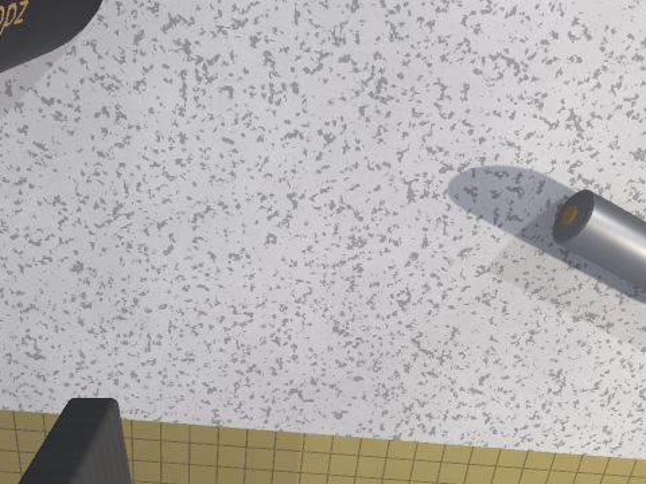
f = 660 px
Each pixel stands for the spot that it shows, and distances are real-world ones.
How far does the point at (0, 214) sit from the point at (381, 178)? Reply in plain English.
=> The straight-line distance between the point at (381, 178) and the point at (0, 214) is 118 mm.
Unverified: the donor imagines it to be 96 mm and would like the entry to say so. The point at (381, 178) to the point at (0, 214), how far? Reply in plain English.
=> The 3D distance between the point at (381, 178) and the point at (0, 214) comes to 118 mm.
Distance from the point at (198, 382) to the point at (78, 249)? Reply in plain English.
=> Going straight from the point at (78, 249) to the point at (198, 382) covers 62 mm.
